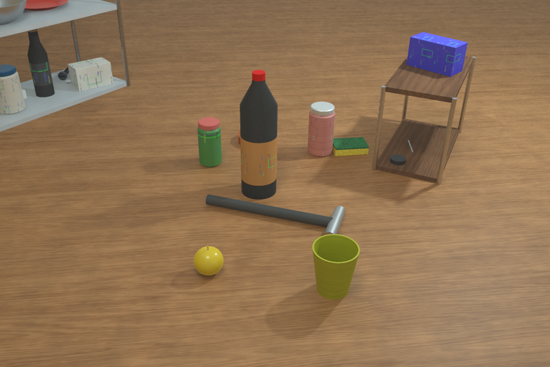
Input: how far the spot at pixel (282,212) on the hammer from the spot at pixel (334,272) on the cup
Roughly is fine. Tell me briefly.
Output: I get 30 centimetres.
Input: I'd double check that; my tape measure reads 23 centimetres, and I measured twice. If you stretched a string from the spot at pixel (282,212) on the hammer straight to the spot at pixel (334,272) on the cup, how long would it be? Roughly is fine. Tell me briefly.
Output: That's given as 23 centimetres.
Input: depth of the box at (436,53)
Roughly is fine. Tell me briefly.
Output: 116 centimetres from the camera.
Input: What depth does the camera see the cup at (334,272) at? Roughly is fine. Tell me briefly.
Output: 82 centimetres from the camera.
